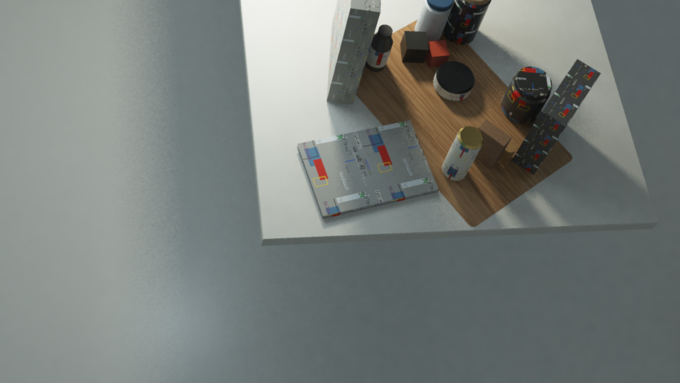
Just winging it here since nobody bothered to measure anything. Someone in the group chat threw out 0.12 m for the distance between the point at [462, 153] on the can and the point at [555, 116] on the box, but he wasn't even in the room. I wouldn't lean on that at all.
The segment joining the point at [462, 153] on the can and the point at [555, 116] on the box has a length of 0.19 m.
